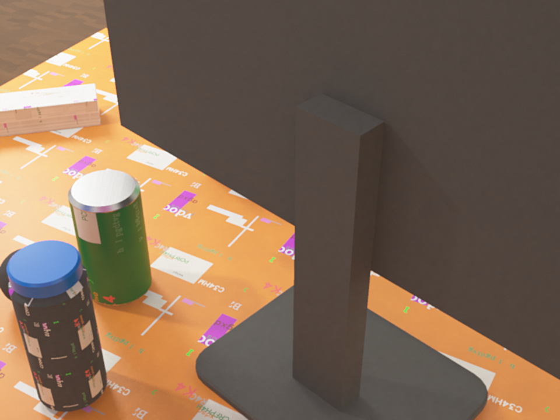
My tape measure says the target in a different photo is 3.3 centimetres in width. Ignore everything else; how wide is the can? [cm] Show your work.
Distance from the camera ≈ 74.4 cm
Endpoints: (77, 243), (145, 232)
Apparent span = √((145 - 77)² + (243 - 232)²) = 69 px
Focal length ≈ 790 px
Physical span = distance from the camera · apparent span / focal length = 74.4 · 69 / 790 = 6.5 cm
